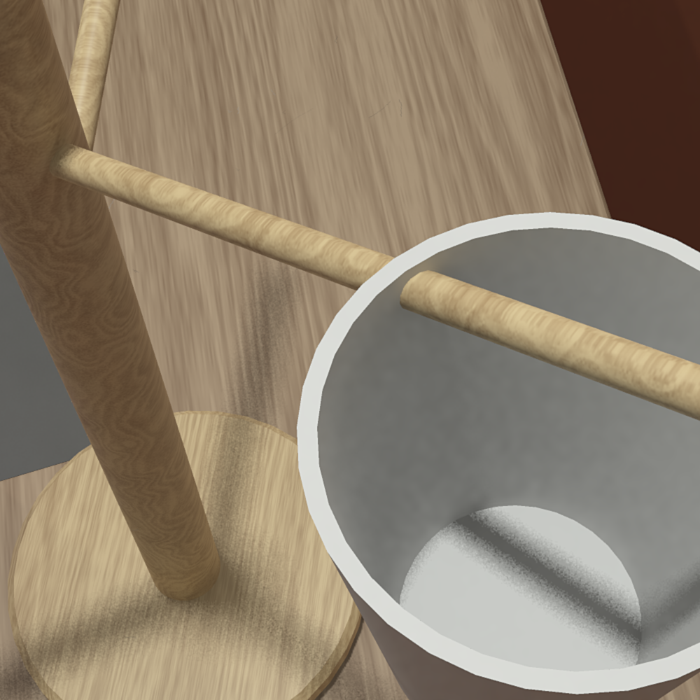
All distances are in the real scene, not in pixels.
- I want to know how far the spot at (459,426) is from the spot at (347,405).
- 4.5 centimetres
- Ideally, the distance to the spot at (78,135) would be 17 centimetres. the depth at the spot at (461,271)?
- 22.1 centimetres
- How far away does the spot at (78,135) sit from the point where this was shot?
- 27.9 centimetres
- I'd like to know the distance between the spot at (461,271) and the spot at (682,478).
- 5.9 centimetres
